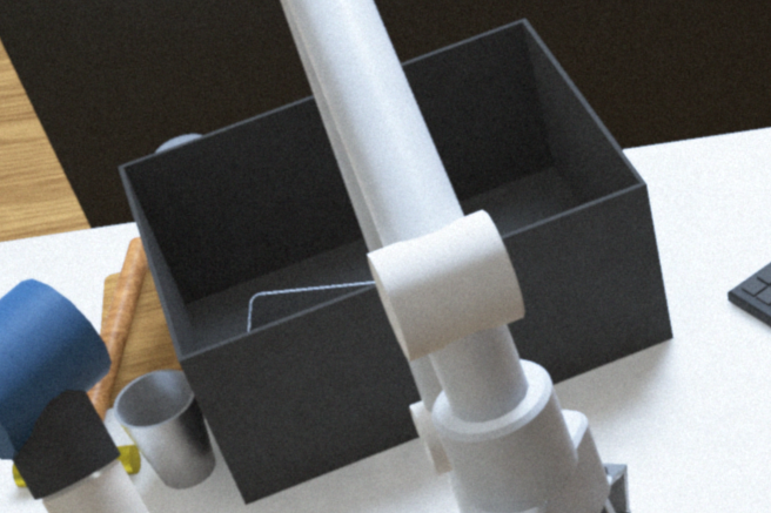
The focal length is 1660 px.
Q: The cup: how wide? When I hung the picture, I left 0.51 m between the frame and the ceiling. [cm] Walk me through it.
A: Distance from the camera ≈ 140.0 cm
Edge pixels: (136, 446), (202, 413)
Size in the image = √((202 - 136)² + (446 - 413)²) = 74 px
Physical size = distance from the camera × size in the image / focal length = 140.0 × 74 / 1660 = 6.2 cm
